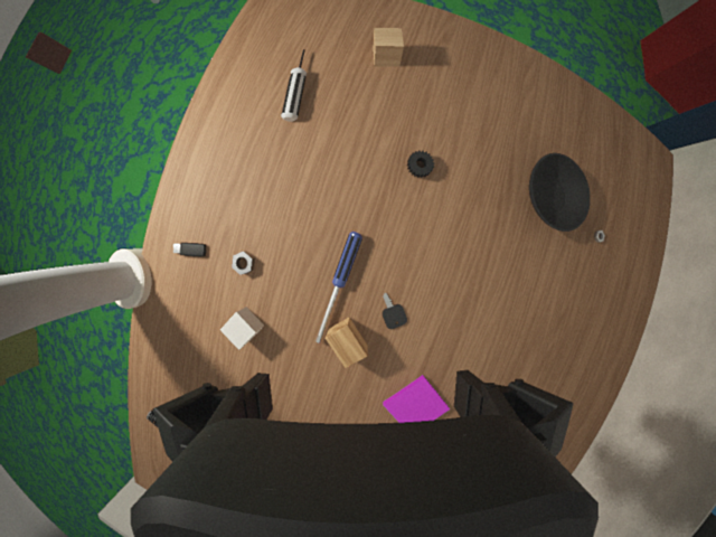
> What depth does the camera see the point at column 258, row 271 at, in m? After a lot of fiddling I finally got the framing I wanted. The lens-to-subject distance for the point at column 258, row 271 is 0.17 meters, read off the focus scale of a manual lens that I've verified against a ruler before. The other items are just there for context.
0.17 m.
